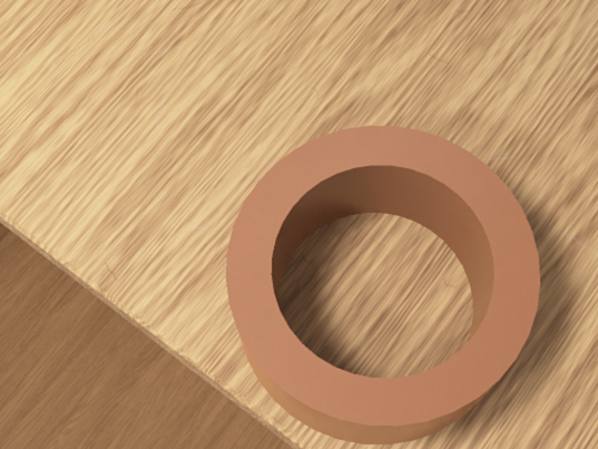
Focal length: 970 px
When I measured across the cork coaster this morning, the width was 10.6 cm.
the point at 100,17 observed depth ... 42.1 cm
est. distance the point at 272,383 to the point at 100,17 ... 18.9 cm
